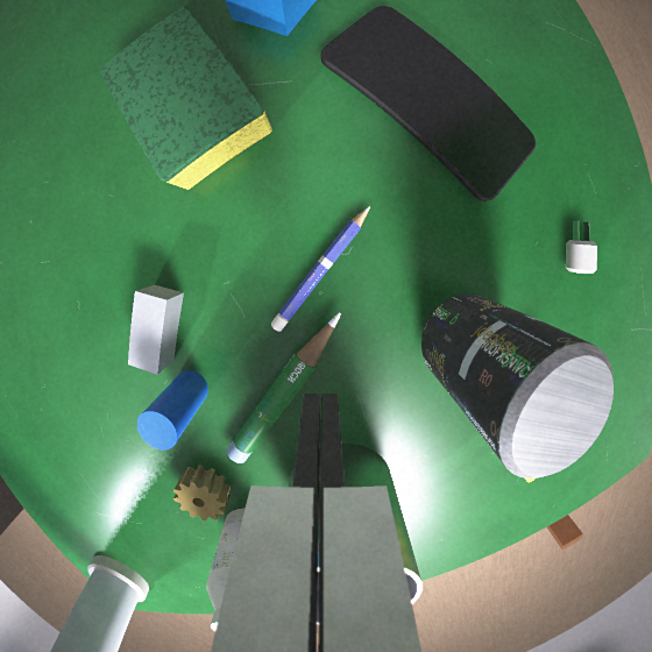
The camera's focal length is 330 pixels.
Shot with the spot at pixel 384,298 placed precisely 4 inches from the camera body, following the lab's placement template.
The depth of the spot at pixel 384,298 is 4 inches.
